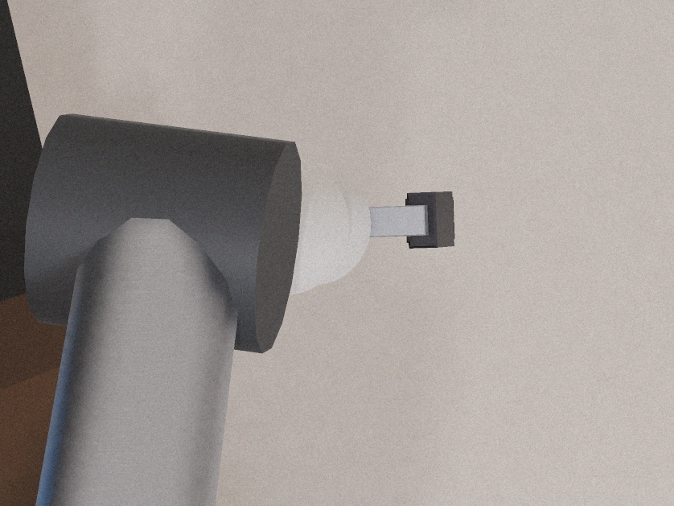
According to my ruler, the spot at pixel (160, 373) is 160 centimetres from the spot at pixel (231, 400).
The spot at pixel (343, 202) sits 161.6 centimetres from the camera.
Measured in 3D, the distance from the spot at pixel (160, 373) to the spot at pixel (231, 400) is 160 centimetres.
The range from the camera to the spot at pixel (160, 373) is 135.9 centimetres.
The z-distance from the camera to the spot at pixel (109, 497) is 130.4 centimetres.
